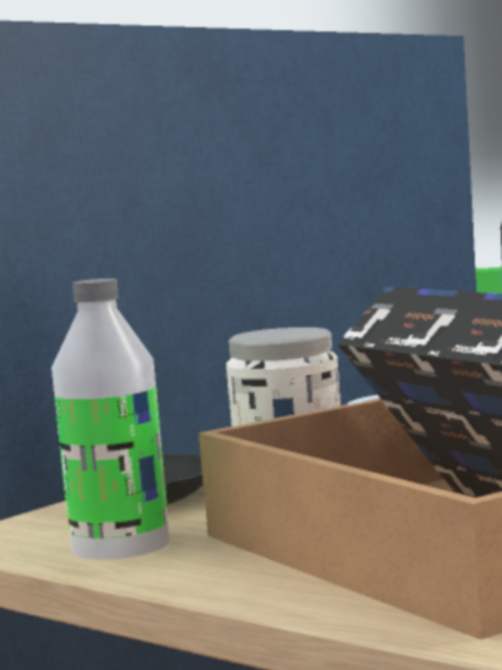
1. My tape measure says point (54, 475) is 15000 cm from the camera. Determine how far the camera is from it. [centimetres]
About 142 cm, going by the photo. Is 15000 cm a typo?
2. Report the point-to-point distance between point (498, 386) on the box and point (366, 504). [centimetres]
about 11.8 cm
